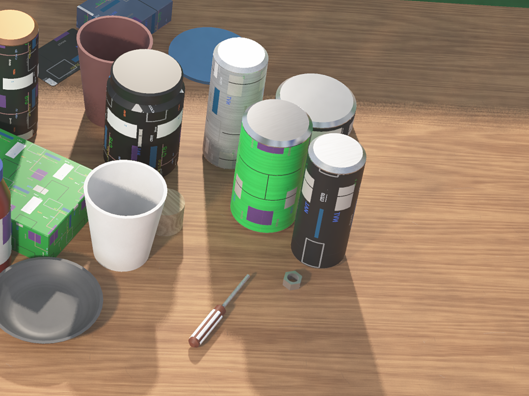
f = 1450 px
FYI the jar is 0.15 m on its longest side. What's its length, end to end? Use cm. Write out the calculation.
Physical span ~ 15.0 cm, as given
Answer: 15.0 cm
